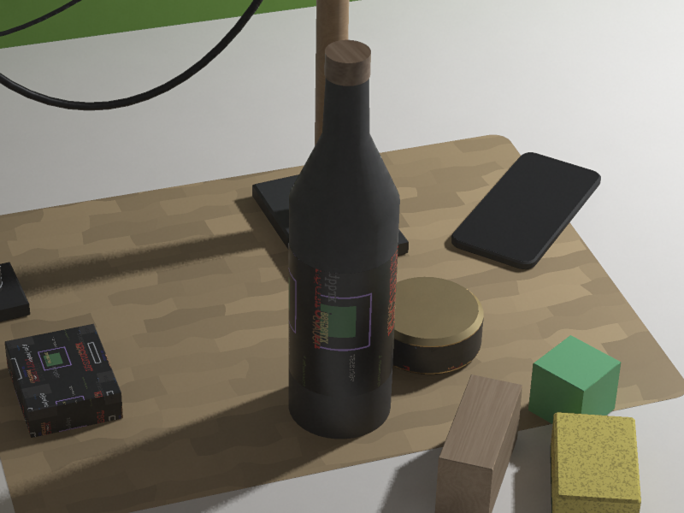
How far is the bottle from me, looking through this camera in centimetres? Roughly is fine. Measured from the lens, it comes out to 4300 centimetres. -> I think there's been a mix-up: it looks like 127 centimetres, not 4300 centimetres.
